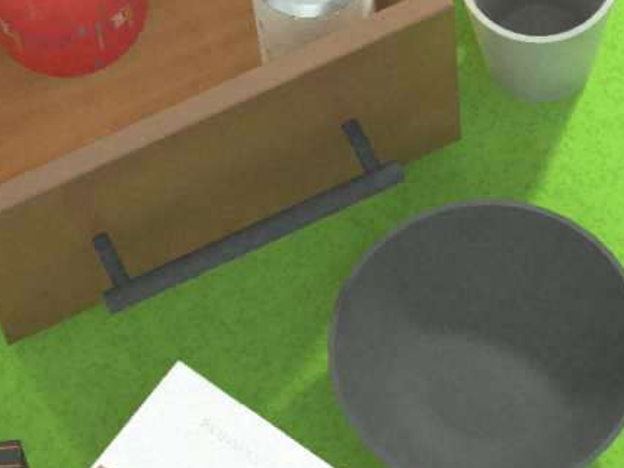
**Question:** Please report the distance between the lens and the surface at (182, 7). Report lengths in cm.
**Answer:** roughly 200 centimeters

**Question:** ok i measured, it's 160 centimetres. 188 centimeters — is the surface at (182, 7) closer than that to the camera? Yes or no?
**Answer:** yes

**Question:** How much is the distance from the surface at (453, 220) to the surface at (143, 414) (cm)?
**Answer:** roughly 14 centimeters

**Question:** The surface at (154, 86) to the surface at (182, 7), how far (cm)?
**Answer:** roughly 3 centimeters

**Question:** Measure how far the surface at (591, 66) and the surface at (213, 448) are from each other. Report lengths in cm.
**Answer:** roughly 22 centimeters

